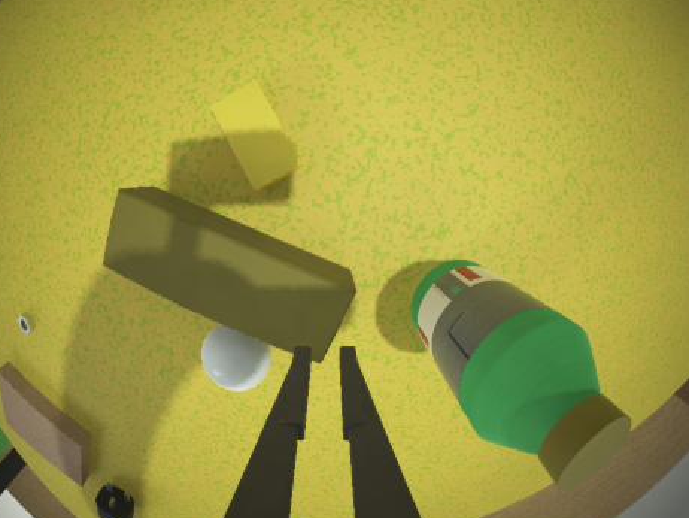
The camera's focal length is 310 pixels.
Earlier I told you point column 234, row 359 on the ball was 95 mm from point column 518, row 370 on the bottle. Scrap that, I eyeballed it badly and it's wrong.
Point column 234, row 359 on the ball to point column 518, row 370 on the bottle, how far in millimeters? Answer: 125 mm
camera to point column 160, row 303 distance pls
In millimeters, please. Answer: 173 mm
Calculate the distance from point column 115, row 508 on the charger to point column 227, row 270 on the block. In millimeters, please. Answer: 334 mm
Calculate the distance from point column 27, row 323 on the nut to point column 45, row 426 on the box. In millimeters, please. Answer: 116 mm
